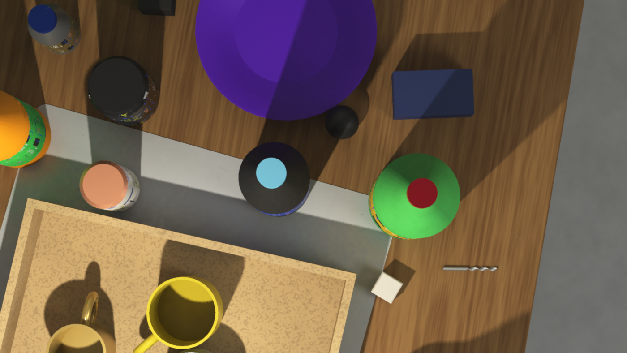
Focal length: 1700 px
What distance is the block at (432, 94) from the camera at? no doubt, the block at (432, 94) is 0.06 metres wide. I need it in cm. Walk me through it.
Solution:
Actual span ≈ 6.0 cm, as given
Opposite edges: (431, 70), (433, 117)
Apparent span = sqrt((433 - 431)^2 + (117 - 70)^2) = 47 px
Depth = focal length * actual span / apparent span = 1700 * 6.0 / 47 = 217.0 cm
